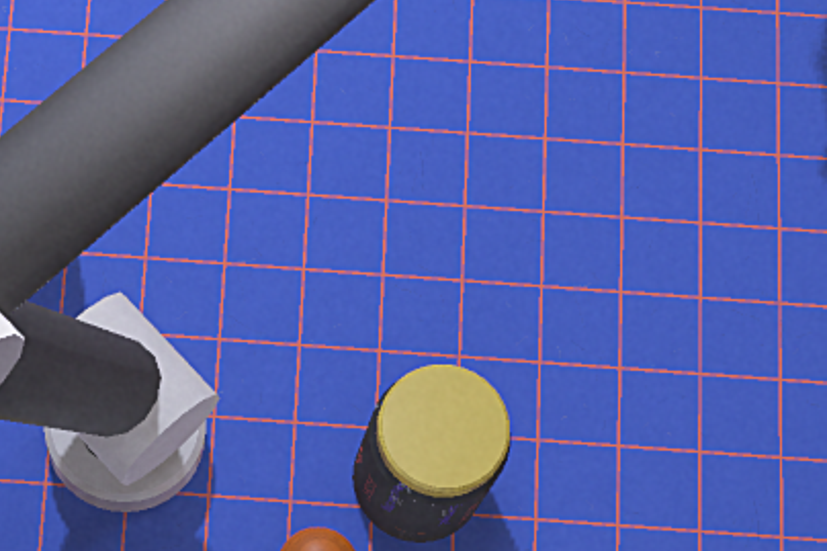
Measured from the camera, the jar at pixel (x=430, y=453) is 116.5 centimetres away.
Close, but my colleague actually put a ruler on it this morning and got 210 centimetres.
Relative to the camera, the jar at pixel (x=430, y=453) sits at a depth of 210 centimetres.
